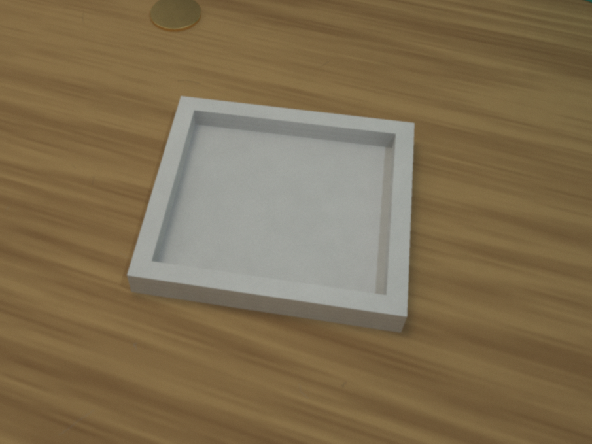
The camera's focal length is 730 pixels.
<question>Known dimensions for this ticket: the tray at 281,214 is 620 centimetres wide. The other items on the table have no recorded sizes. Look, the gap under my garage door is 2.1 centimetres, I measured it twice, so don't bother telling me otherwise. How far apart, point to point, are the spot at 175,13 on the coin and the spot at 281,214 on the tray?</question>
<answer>12.3 centimetres</answer>
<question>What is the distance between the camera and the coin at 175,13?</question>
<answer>33.5 centimetres</answer>
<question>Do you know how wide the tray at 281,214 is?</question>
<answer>I think there's been a mix-up: it looks like 9.1 centimetres, not 620 centimetres.</answer>
